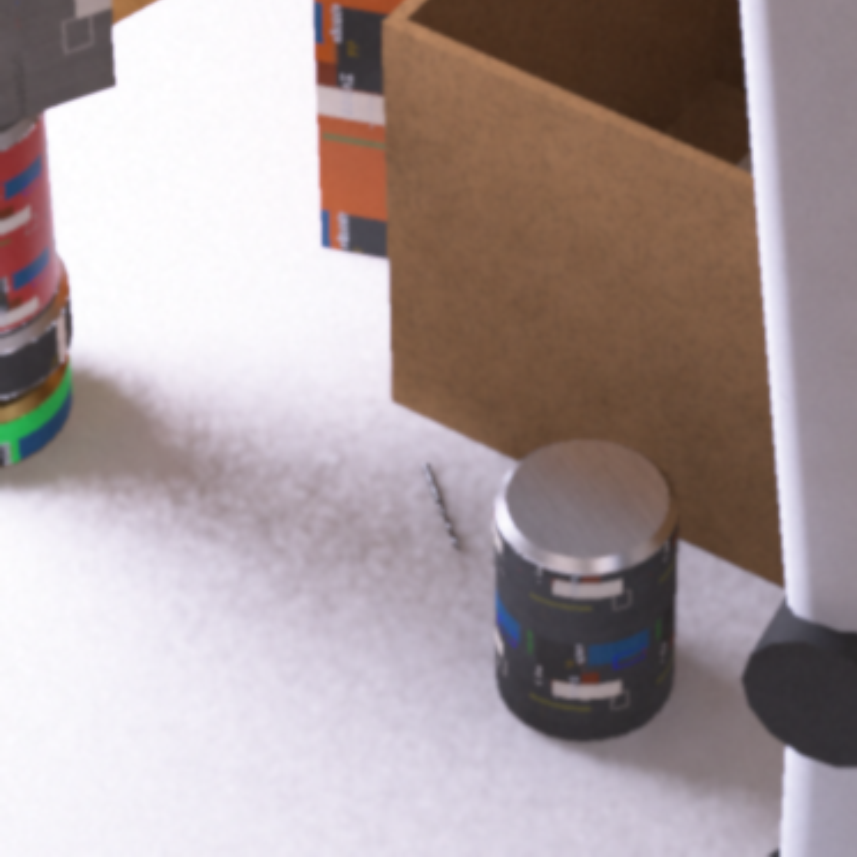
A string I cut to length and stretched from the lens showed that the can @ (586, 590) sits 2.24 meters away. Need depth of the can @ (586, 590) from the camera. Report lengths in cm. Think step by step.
Depth = 224.0 cm, as given
Answer: 224.0 cm
